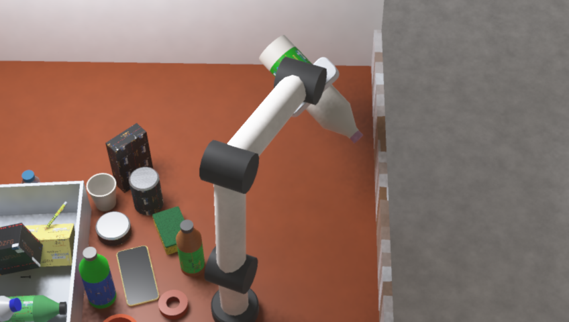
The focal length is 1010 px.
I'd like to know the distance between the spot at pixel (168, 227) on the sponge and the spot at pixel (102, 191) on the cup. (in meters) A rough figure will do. 0.2
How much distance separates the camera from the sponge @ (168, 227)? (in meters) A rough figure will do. 2.5
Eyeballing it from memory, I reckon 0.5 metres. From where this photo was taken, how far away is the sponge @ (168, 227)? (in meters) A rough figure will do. 2.5
